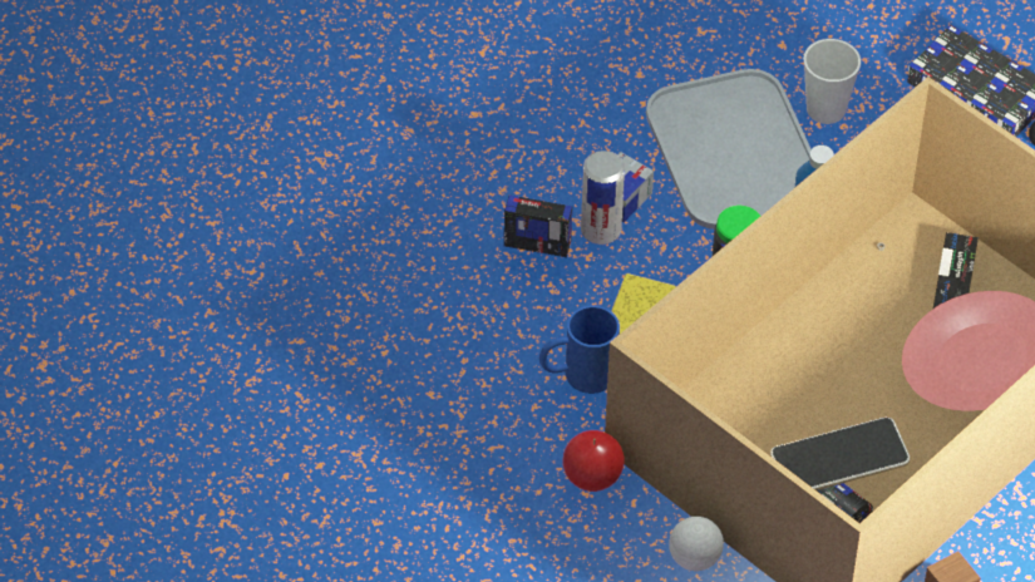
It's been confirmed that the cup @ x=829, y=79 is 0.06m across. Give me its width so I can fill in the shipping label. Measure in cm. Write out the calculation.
Physical span = 6.0 cm, as given
No estimate is needed, so the answer is 6.0 cm.
